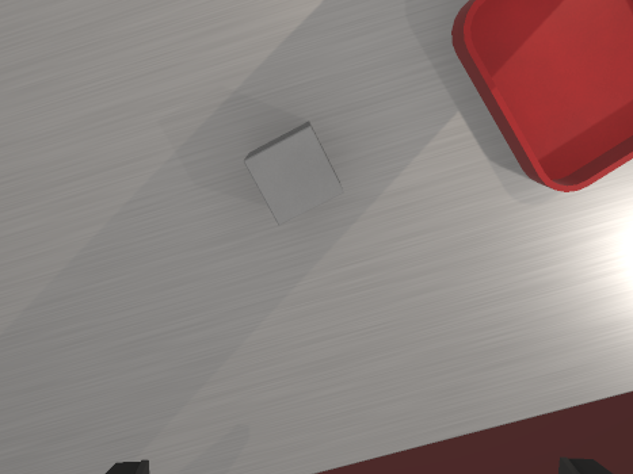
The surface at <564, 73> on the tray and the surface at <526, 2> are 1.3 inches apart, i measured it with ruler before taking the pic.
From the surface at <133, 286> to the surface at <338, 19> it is 5.8 inches.
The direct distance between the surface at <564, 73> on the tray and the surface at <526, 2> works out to 1.3 inches.
